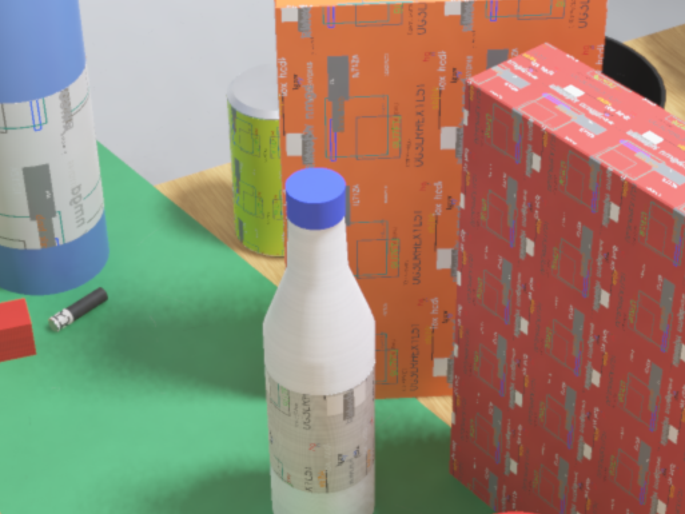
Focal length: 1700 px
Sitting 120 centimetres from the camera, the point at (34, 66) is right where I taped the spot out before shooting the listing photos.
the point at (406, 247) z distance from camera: 114.2 centimetres.
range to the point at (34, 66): 120 centimetres.
